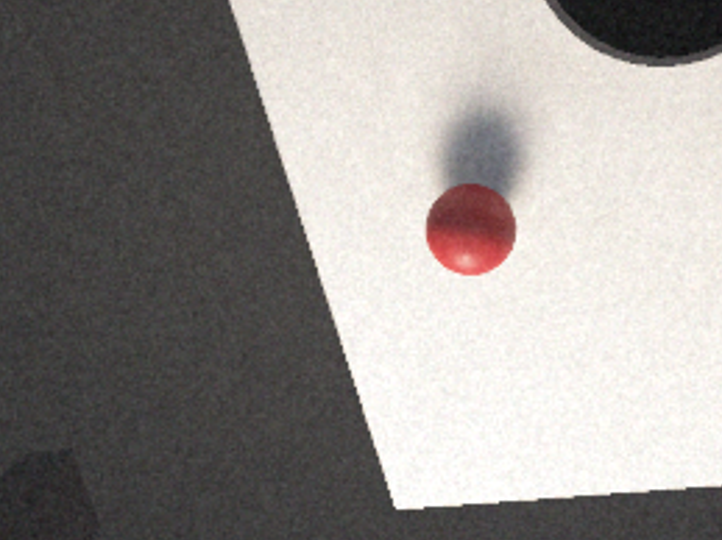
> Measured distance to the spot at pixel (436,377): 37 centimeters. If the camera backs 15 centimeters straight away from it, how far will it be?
Going by the figure you gave, it's 52 centimeters.
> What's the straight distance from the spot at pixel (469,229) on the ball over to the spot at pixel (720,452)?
Straight line: 15 centimeters.
